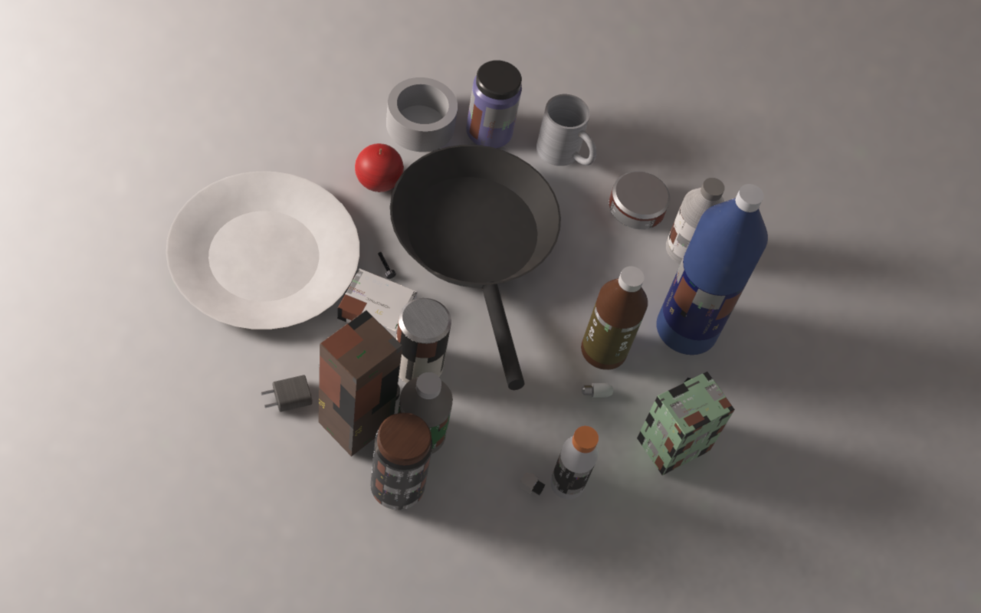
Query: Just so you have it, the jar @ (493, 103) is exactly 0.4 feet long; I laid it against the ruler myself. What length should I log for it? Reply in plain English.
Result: It's 0.4 feet long.
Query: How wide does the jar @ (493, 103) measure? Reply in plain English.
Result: 0.2 feet
